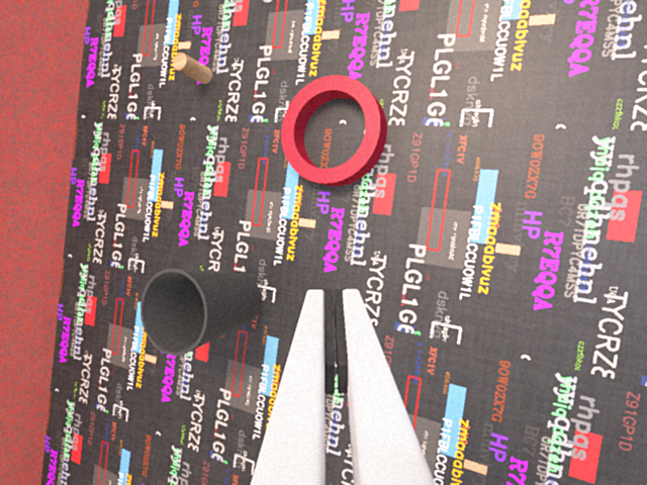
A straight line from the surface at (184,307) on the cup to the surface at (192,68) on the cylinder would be 0.262 m long.
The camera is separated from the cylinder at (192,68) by 0.463 m.
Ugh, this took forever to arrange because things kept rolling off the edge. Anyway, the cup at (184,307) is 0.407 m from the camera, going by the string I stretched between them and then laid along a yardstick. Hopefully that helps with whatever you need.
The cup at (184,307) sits 0.407 m from the camera.
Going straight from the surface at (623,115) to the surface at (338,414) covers 0.342 m.
